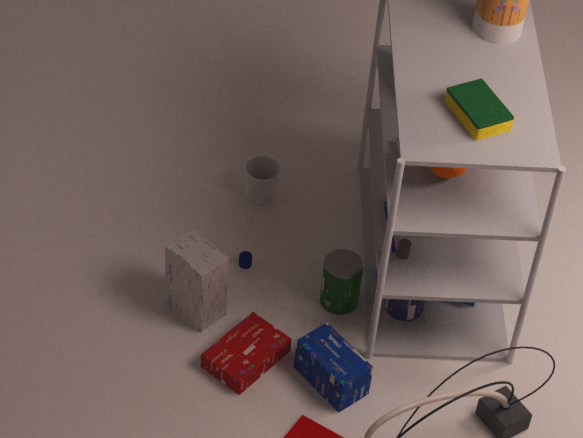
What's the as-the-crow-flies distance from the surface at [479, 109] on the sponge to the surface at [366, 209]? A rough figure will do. About 2 feet, straight-line.
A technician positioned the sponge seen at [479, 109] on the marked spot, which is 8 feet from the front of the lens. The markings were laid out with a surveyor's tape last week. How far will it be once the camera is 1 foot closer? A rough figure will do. That would be 7 feet.
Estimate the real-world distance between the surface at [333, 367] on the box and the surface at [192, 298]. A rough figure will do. Straight line: 1 foot.
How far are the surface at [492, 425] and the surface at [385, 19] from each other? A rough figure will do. 4 feet
